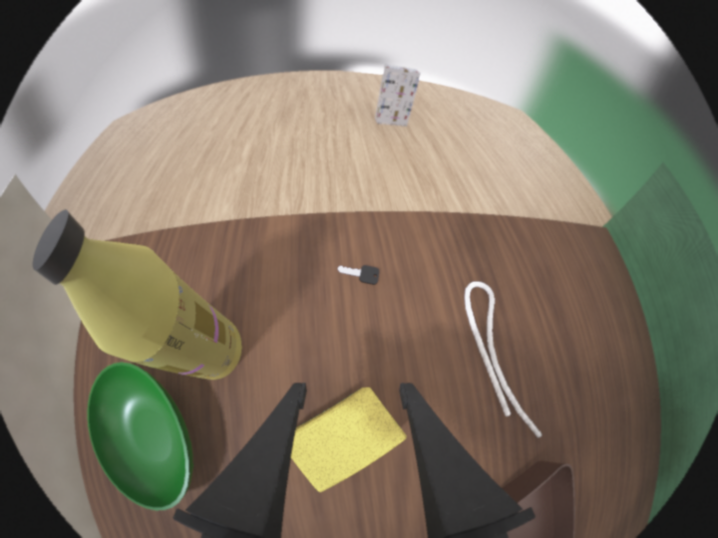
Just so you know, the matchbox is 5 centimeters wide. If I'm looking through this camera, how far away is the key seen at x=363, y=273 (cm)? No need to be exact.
Approx. 26 centimeters.
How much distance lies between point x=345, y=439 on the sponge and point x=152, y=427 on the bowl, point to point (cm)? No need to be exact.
Approx. 21 centimeters.
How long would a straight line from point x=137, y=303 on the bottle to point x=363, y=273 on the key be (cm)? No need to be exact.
Approx. 21 centimeters.
